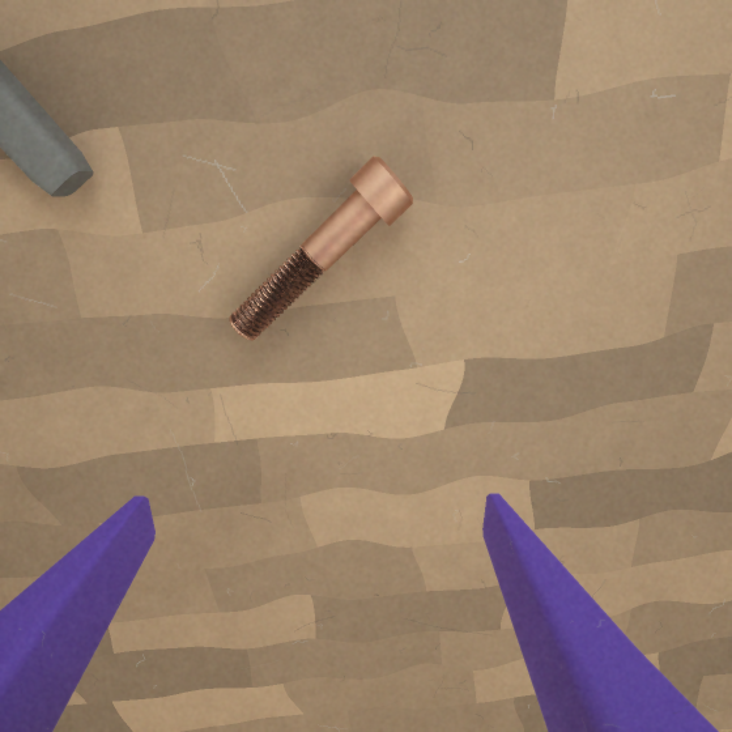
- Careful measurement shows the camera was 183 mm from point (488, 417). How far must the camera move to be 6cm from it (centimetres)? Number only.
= 12.3
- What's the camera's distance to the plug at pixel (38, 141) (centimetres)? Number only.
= 13.1
